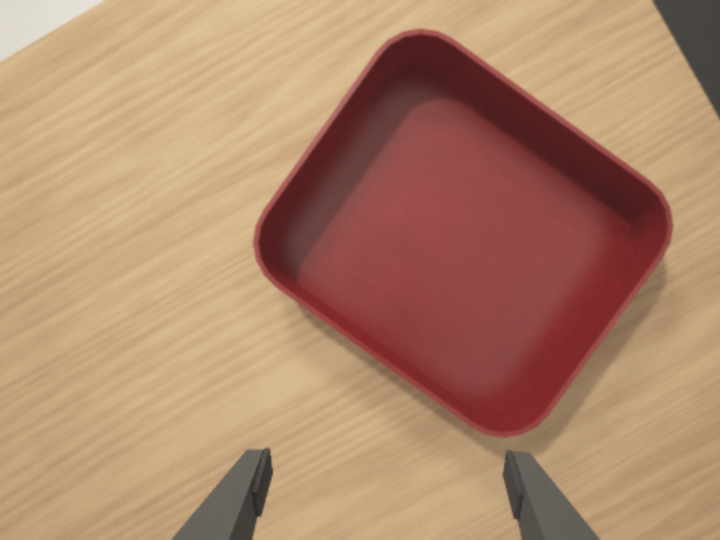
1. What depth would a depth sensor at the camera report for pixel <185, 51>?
405 mm
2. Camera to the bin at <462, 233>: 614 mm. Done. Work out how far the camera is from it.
614 mm
